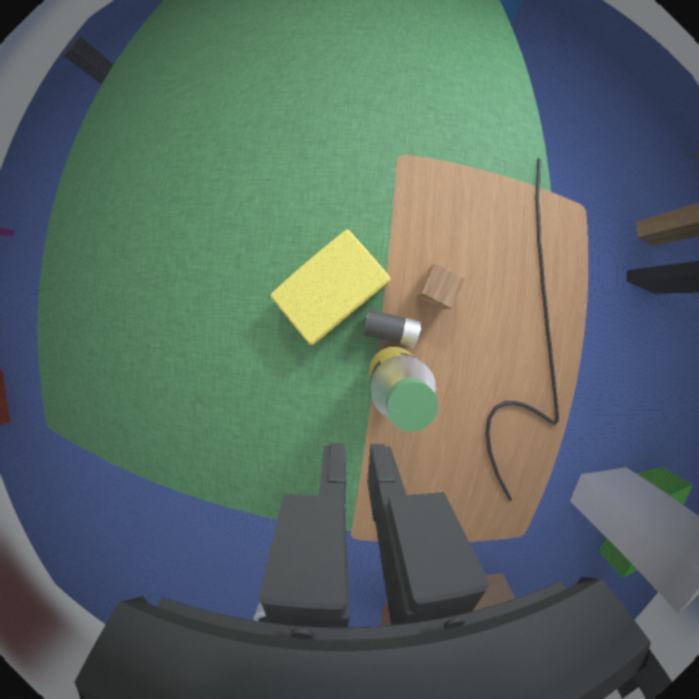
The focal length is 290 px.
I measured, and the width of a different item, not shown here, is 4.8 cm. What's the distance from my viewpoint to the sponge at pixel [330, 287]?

25.4 cm

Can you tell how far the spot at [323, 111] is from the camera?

26.2 cm

